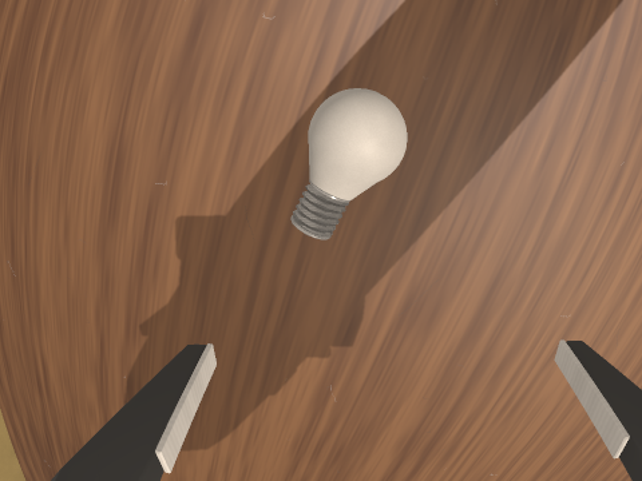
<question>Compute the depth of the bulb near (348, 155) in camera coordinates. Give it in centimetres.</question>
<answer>around 19.1 cm</answer>
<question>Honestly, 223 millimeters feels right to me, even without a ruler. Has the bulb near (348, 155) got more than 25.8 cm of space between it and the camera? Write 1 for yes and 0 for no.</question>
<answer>0</answer>
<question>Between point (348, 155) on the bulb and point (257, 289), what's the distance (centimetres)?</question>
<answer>around 12.8 cm</answer>
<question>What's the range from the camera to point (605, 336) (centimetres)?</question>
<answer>around 26.9 cm</answer>
